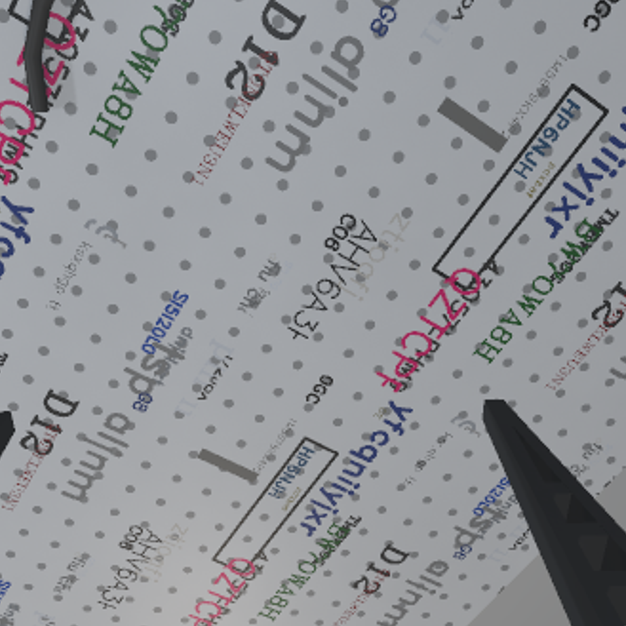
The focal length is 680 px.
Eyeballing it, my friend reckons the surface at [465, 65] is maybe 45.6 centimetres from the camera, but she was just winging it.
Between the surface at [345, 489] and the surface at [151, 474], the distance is 8.4 centimetres.
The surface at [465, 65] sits 22.6 centimetres from the camera.
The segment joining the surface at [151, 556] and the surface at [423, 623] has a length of 13.8 centimetres.
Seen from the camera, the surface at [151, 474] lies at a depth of 28.5 centimetres.
